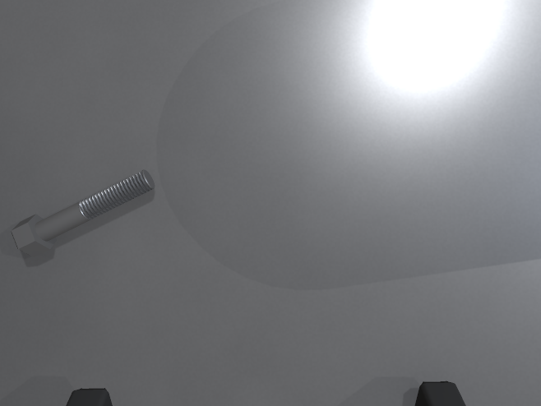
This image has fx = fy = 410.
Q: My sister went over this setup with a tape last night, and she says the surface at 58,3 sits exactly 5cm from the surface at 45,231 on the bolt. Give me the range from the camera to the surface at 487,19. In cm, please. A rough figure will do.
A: Depth: 8cm.
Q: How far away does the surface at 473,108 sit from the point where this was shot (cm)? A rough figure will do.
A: It's 8cm away.
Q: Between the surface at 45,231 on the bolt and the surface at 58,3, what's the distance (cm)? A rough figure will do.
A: Using the given value, 5cm.
